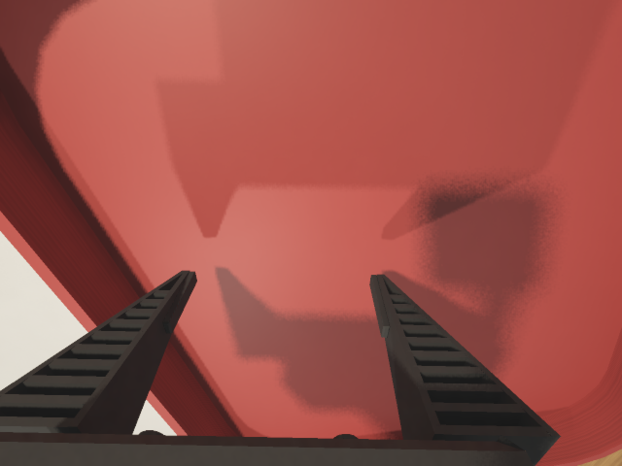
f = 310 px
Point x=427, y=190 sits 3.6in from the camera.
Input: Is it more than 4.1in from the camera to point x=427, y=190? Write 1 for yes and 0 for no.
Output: 0
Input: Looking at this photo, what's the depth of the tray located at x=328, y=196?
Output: 3.6in
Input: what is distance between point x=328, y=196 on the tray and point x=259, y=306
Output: 2in
